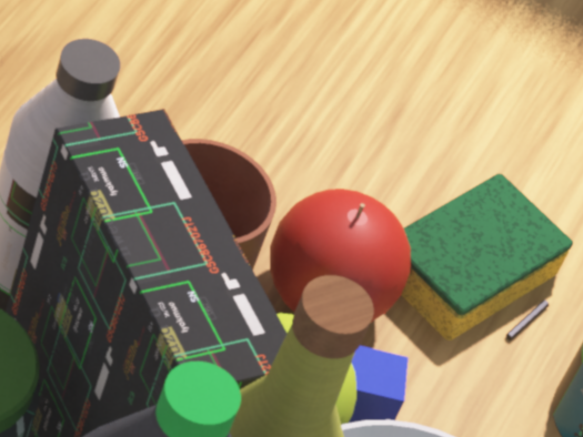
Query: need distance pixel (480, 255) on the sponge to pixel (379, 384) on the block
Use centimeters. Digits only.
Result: 12
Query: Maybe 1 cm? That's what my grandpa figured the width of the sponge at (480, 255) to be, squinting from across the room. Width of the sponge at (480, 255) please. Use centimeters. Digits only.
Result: 7
